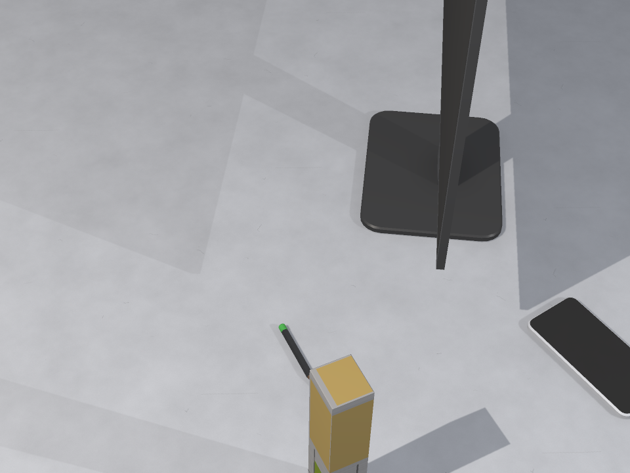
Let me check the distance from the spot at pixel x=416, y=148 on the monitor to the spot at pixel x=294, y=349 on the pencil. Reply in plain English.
About 352 millimetres, straight-line.

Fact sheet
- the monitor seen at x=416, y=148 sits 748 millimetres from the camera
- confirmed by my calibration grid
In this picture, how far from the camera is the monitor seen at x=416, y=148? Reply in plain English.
No need to estimate: it's 748 millimetres.

